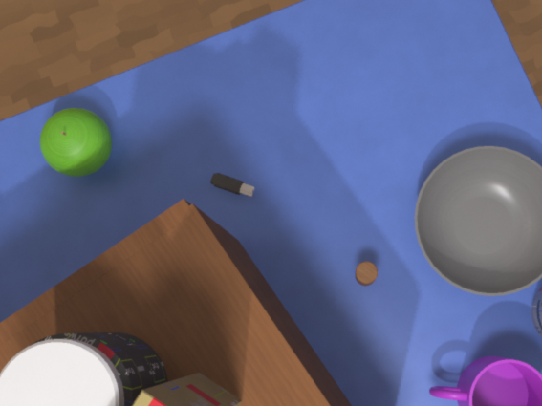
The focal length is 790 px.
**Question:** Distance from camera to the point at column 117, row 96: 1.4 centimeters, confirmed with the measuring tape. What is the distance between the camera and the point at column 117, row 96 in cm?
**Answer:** Roughly 98 centimeters. The 1.4 centimeters figure must have the wrong number or unit.

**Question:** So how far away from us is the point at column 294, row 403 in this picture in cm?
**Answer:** 62.8 centimeters

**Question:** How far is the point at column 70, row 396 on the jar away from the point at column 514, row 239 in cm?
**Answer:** 57.2 centimeters

